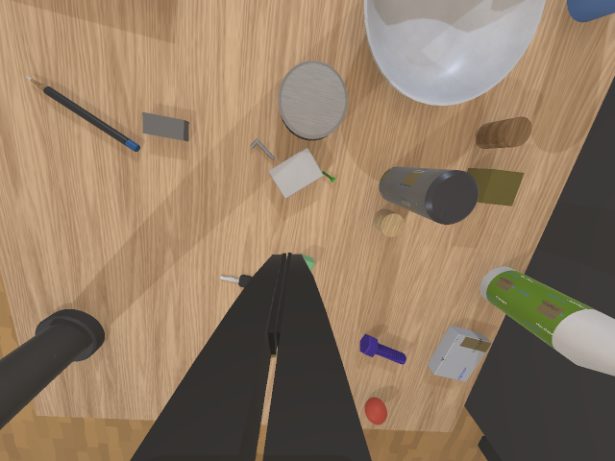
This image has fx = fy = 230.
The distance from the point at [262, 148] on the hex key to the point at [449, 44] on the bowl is 274 millimeters.
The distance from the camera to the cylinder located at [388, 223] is 330 millimeters.
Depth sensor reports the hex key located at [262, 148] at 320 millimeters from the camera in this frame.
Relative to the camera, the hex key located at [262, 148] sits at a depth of 320 millimeters.
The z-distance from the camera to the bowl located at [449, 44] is 298 millimeters.
